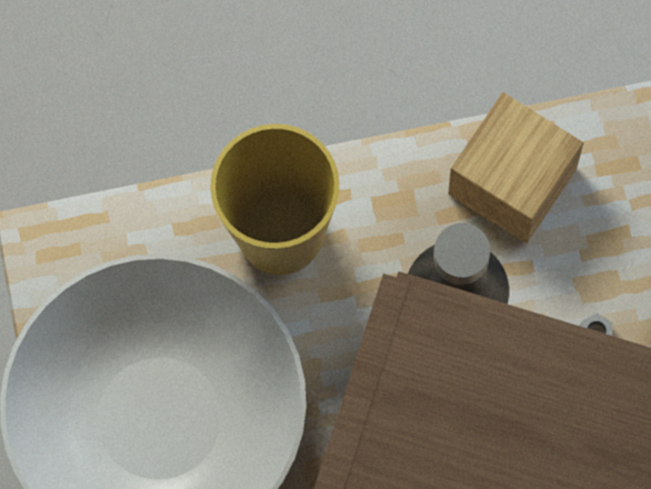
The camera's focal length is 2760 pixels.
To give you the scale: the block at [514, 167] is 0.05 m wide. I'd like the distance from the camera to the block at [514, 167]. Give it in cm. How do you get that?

True span = 5.0 cm (given)
Endpoints: (471, 139), (558, 195)
Span in pixels = √((558 - 471)² + (195 - 139)²) = 103 px
Depth = focal length × true span / span in pixels = 2760 × 5.0 / 103 = 134.0 cm
